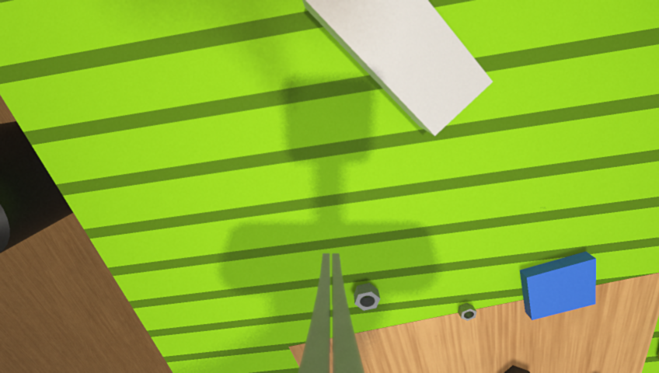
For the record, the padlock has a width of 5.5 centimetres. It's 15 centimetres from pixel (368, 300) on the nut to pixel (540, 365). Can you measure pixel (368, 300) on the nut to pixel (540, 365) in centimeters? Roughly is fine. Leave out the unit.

15

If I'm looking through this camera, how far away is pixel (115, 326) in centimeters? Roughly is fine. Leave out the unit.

103

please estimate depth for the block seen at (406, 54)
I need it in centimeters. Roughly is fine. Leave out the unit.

10

